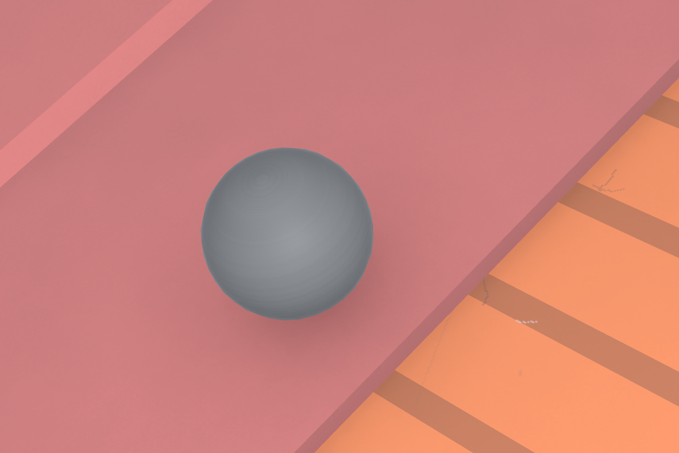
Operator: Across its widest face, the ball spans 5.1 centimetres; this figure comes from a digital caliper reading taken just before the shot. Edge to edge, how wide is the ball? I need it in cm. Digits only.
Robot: 5.1
